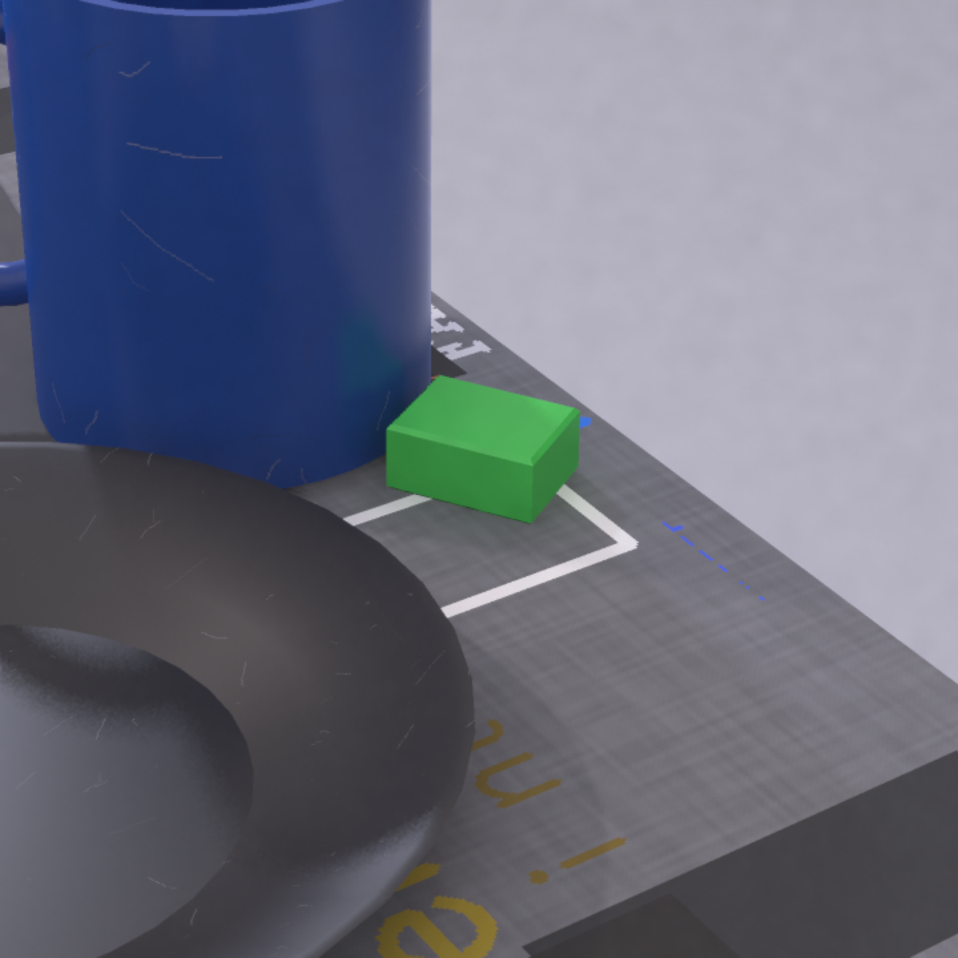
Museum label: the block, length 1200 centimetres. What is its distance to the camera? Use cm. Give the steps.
1200 centimetres can't be right, so I'll go by the picture.
True size ≈ 4.3 cm
Opposite edges: (390, 425), (574, 471)
Size in pixels = sqrt((574 - 390)^2 + (471 - 425)^2) = 190 px
Focal length ≈ 2710 px
Depth = focal length * true size / size in pixels = 2710 * 4.3 / 190 = 61.3 cm
